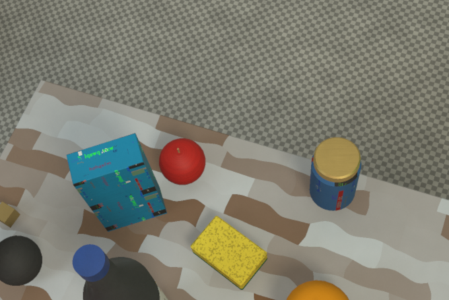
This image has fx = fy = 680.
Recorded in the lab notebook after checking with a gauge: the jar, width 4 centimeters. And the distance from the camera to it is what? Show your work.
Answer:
Actual span ≈ 4.0 cm, as given
Endpoints: (311, 168), (358, 179)
Apparent span = √((358 - 311)² + (179 - 168)²) = 48 px
Distance from the camera = focal length × actual span / apparent span = 680 × 4.0 / 48 = 56.7 cm
